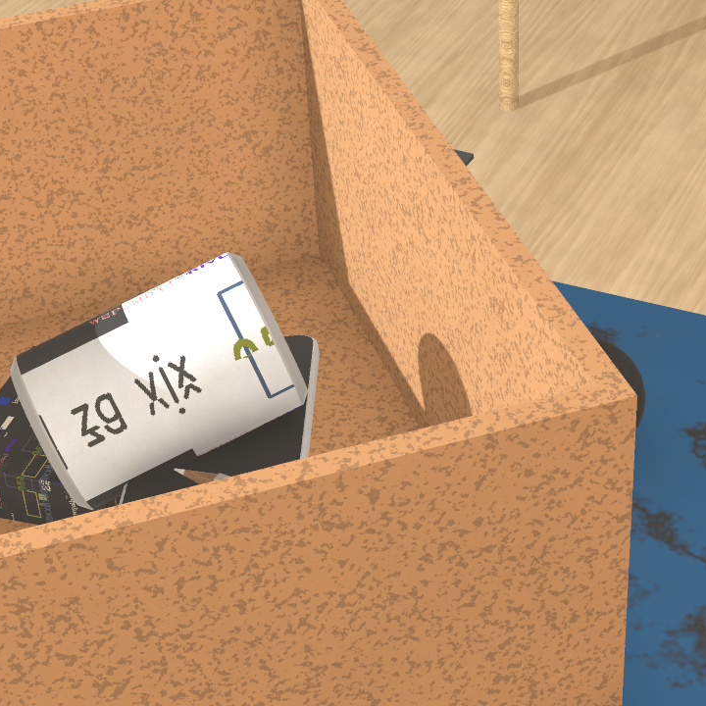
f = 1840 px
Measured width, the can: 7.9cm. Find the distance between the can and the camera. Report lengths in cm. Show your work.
Physical size = 7.9 cm (given)
Opposite edges: (119, 305), (194, 456)
Size in the image = sqrt((194 - 119)^2 + (456 - 305)^2) = 169 px
Depth = focal length * physical size / size in the image = 1840 * 7.9 / 169 = 86.0 cm
